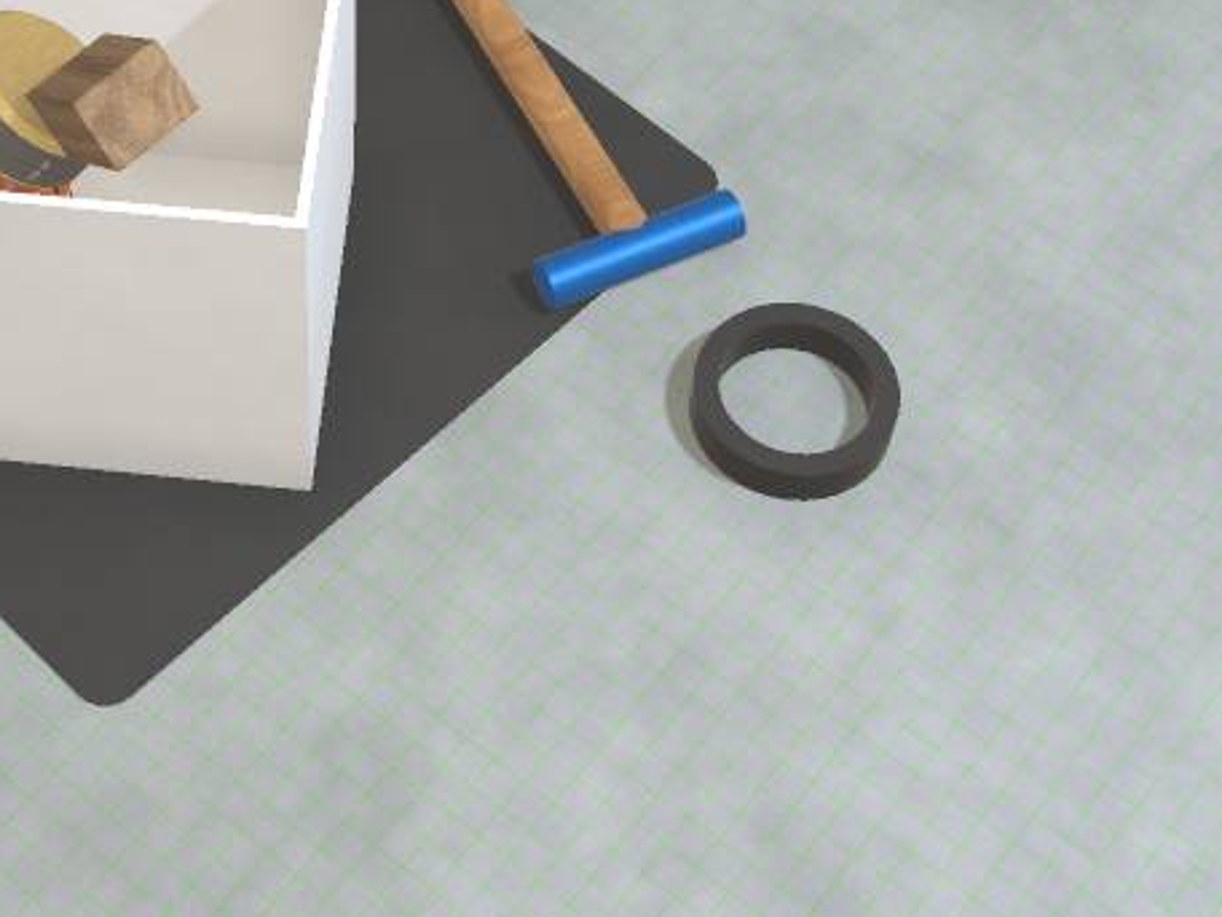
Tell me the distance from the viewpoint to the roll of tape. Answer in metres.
1.32 metres
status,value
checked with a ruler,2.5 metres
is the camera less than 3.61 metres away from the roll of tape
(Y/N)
Y
